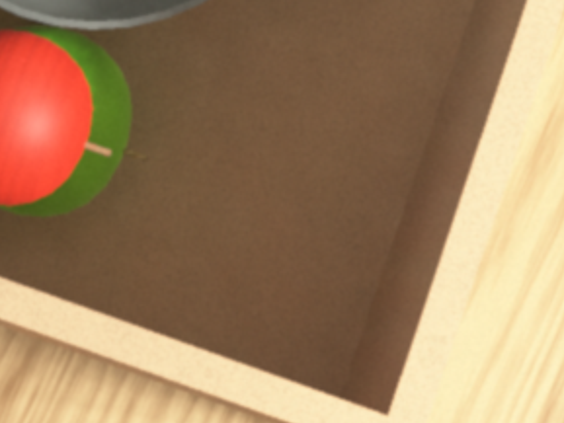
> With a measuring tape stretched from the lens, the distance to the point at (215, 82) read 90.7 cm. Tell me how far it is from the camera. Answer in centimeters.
From what you told me, 90.7 cm.
